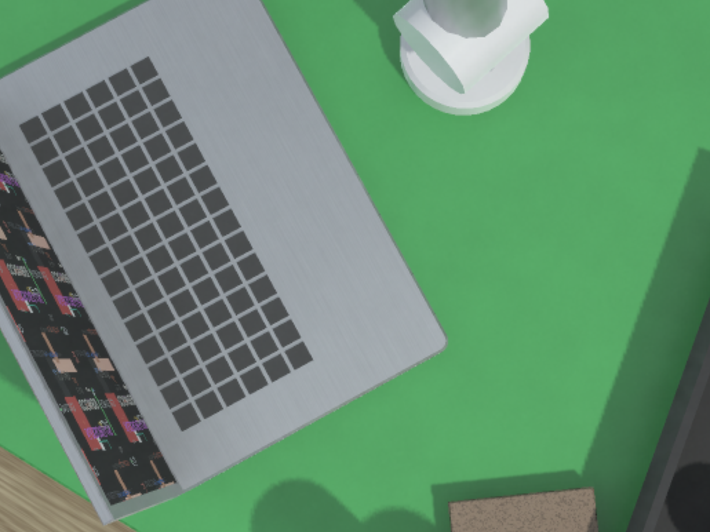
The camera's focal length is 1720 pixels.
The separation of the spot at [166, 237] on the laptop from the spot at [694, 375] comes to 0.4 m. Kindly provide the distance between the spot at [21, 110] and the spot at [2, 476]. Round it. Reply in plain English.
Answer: 0.9 m
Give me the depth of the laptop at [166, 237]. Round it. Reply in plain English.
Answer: 1.3 m from the camera.
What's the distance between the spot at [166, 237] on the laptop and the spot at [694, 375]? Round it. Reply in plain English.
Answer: I get 0.4 m.
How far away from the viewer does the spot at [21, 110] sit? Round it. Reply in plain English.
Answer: 1.3 m.
